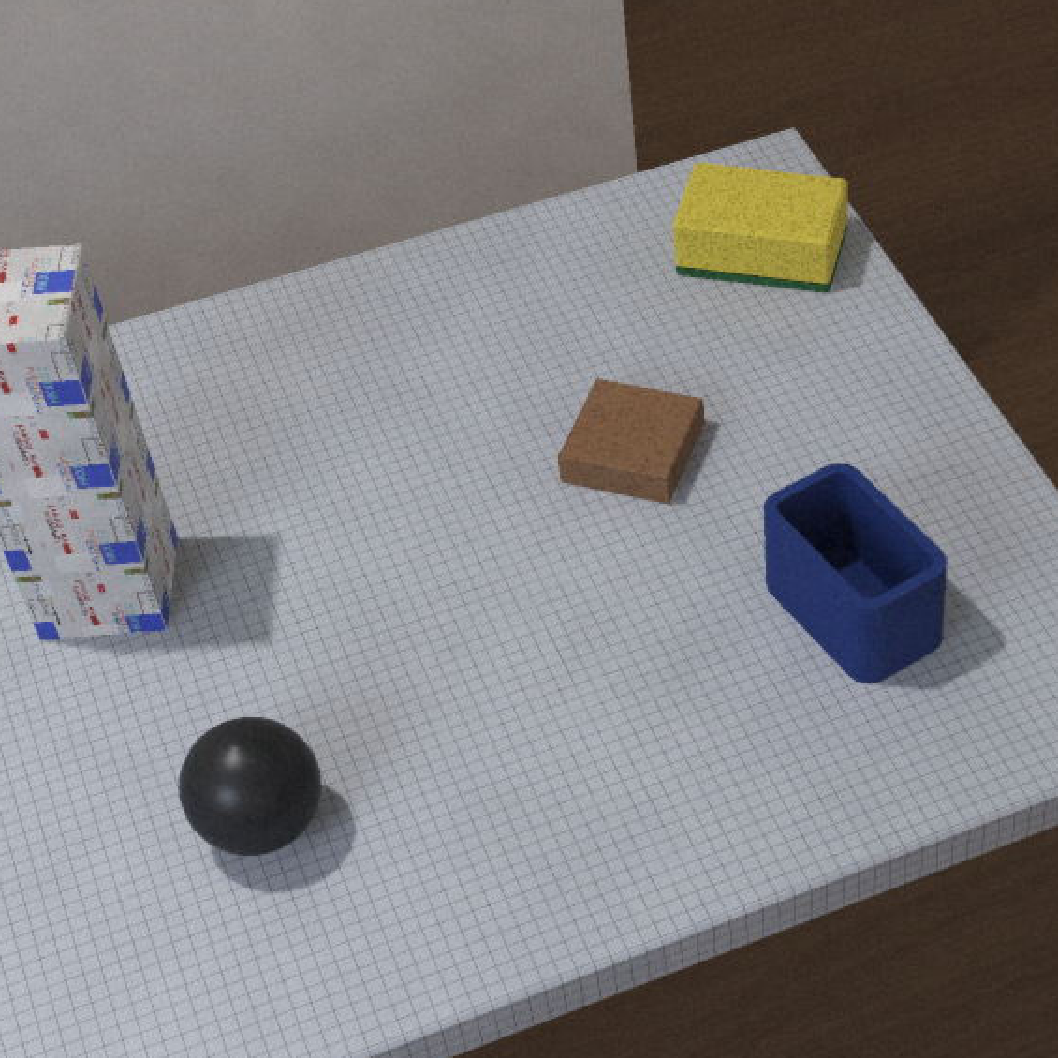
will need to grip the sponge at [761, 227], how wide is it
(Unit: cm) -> Approx. 7cm
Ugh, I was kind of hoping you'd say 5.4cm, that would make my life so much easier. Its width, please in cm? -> Approx. 7cm
